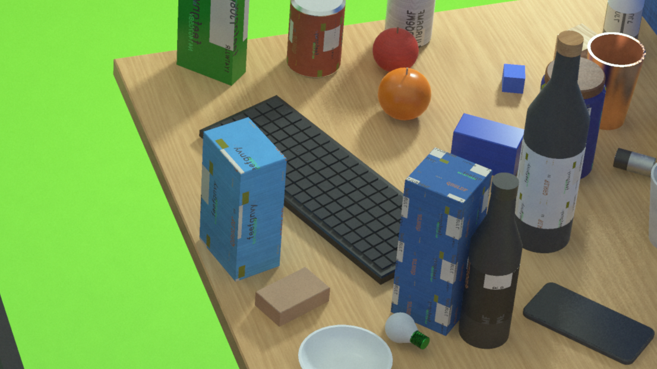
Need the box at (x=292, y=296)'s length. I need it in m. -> About 0.08 metres
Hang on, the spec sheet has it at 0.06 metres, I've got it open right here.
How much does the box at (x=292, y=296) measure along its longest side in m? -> 0.06 metres
